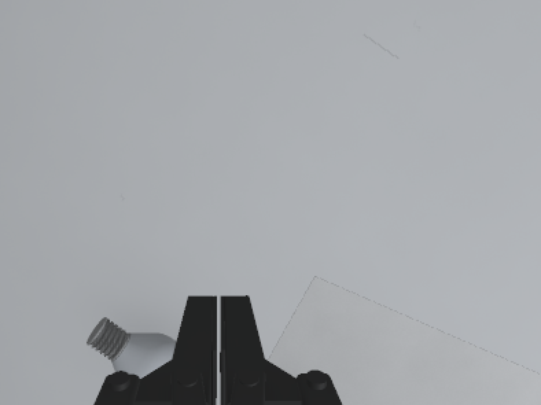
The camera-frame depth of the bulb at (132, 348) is 20cm.
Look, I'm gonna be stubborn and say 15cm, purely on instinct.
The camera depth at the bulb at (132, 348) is 20cm.
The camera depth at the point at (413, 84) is 20cm.
